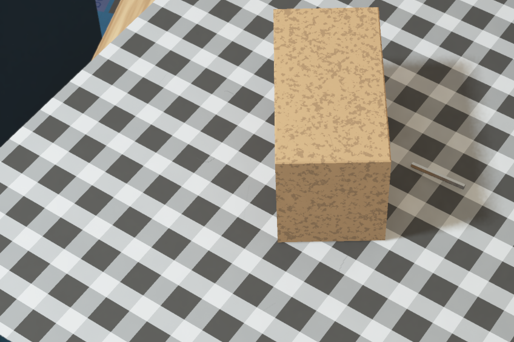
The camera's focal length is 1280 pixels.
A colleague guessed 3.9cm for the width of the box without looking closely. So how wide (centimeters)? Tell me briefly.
My estimate is 6.3cm.
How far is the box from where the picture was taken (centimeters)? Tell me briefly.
That's 71.6cm.
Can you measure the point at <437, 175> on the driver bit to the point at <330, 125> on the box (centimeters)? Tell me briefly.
Looks like 10.1cm.
